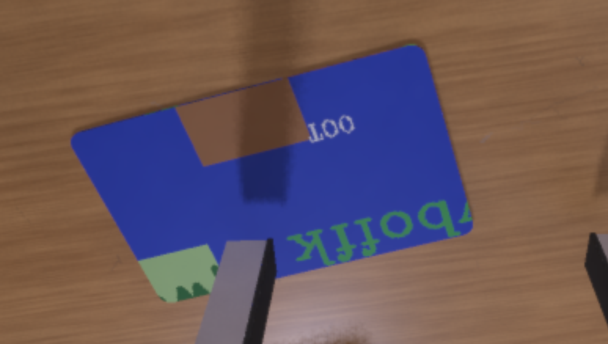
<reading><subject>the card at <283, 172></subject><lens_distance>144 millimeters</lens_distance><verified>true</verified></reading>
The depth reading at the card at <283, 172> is 144 millimeters.
